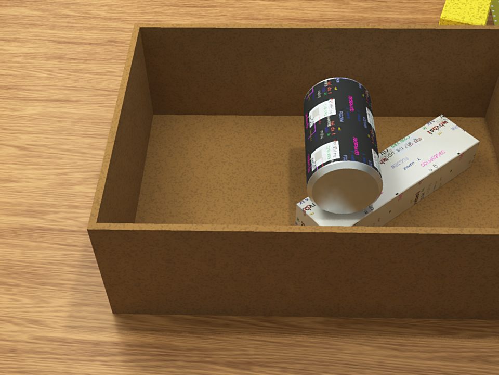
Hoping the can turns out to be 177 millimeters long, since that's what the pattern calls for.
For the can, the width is 64 millimeters.
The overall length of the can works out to 132 millimeters.
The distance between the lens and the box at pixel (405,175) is 654 millimeters.
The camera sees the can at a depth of 589 millimeters.
